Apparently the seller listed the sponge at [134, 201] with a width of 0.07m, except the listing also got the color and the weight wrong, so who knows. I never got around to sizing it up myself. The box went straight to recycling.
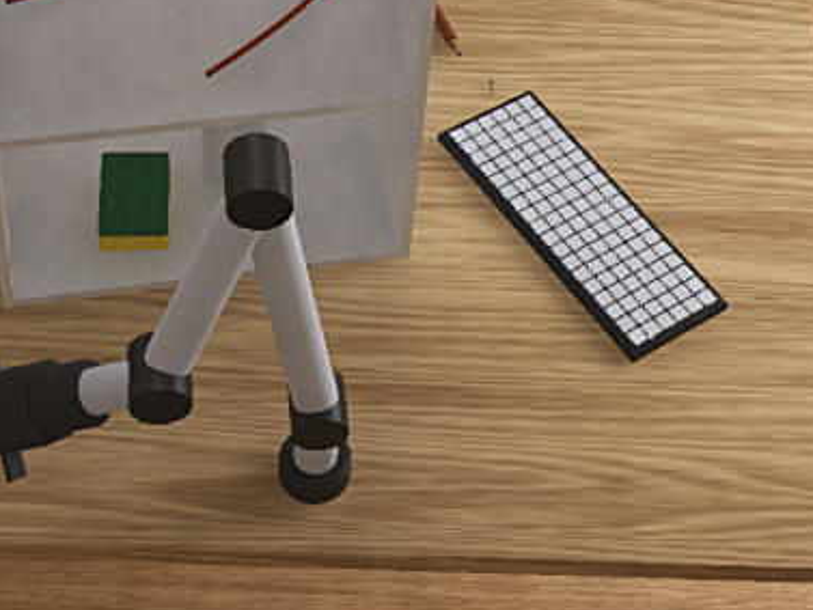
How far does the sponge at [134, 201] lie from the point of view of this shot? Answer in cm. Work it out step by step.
True size ≈ 7.2 cm
Opposite edges: (100, 200), (169, 200)
Size in pixels = 169 − 100 = 69 px
Focal length ≈ 1990 px
Distance from the camera = focal length × true size ÷ size in pixels = 1990 × 7.2 ÷ 69 = 207.7 cm
